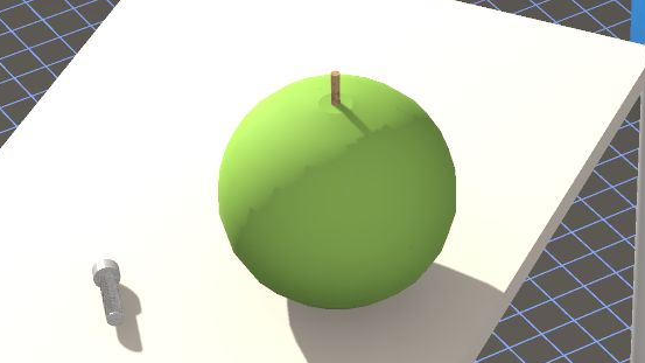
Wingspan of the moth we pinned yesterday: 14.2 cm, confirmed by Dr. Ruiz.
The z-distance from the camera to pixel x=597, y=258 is 353.2 cm.
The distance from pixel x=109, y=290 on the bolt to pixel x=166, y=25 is 13.6 cm.
